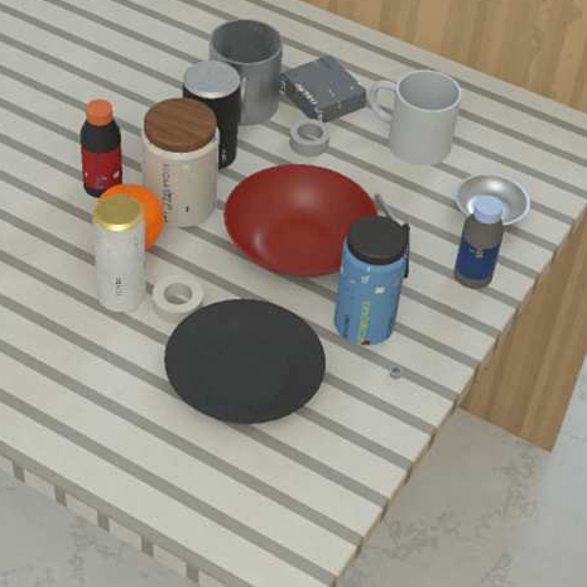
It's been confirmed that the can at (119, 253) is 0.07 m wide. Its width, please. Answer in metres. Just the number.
0.07
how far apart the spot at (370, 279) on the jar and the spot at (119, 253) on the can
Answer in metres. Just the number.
0.35
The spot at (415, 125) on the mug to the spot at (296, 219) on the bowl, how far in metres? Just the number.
0.25
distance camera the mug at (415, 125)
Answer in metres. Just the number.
2.23
